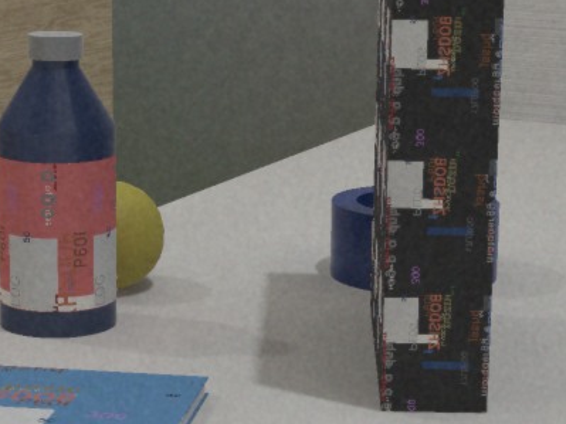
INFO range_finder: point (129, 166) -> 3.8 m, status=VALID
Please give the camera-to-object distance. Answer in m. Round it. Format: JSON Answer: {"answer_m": 3.8}
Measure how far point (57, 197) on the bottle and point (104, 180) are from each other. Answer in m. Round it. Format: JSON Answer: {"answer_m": 0.03}
